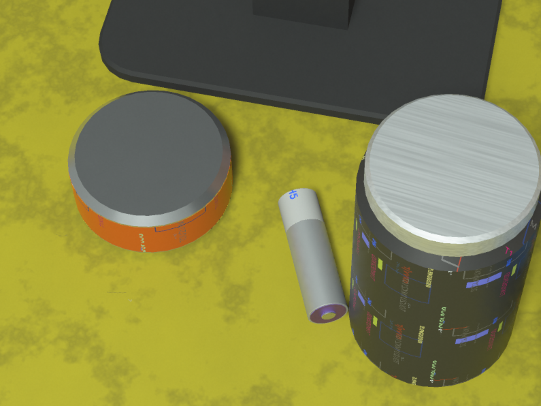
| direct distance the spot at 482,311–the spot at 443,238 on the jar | 6.7 centimetres |
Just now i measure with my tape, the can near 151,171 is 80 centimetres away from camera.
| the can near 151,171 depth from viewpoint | 80 centimetres |
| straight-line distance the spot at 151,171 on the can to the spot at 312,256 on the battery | 9.5 centimetres |
